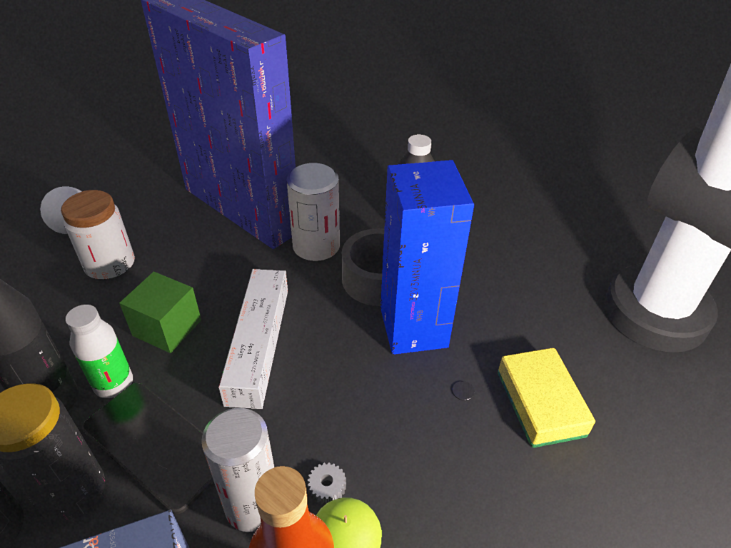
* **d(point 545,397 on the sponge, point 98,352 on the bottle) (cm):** 46.8
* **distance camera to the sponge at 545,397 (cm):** 64
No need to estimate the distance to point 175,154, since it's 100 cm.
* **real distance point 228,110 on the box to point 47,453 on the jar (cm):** 42.8
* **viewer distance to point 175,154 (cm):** 100
